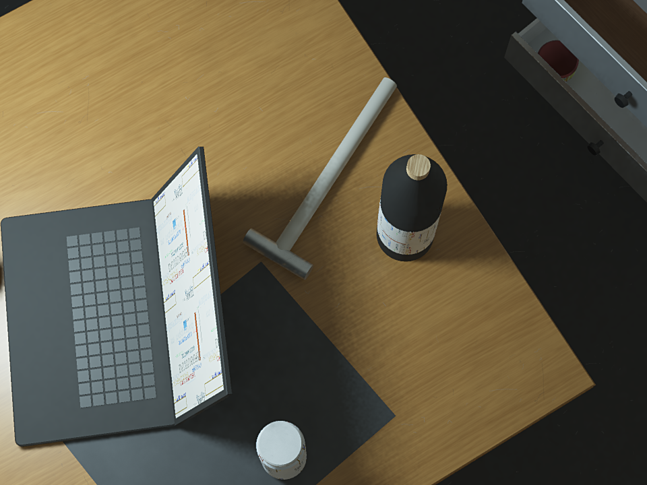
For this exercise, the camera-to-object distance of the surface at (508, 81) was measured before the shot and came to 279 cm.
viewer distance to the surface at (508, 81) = 279 cm
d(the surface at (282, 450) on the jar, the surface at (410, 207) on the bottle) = 37 cm
